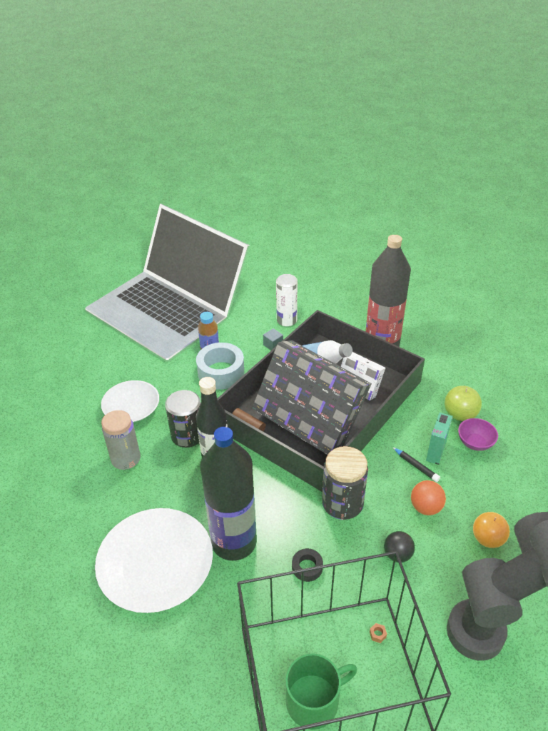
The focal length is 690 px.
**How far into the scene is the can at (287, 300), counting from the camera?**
roughly 1.709 m

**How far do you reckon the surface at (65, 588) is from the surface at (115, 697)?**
roughly 0.228 m

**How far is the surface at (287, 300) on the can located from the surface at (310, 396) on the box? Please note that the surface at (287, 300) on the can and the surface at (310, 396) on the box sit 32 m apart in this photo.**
About 0.366 m, going by the photo. Is 32 m a typo?

